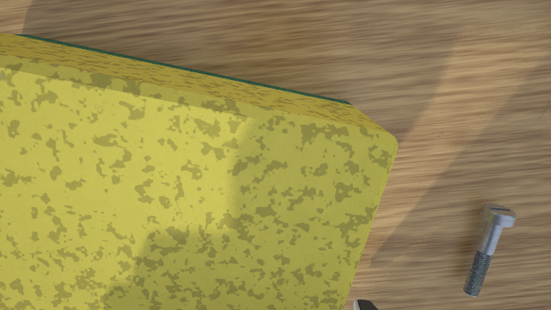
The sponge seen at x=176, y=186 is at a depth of 6.2 cm.
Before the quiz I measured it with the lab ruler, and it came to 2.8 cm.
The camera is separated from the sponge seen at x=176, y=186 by 2.8 cm.
